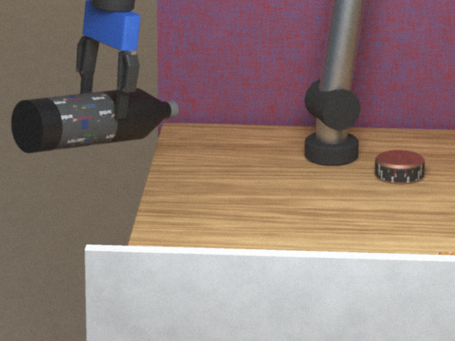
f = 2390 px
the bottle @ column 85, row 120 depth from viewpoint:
12.9 feet.
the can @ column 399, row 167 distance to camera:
13.3 feet.
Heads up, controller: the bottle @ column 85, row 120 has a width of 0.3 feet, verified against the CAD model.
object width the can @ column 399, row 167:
0.3 feet.
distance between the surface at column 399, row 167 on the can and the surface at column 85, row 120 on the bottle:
1.9 feet.
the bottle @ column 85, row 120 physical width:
0.3 feet.
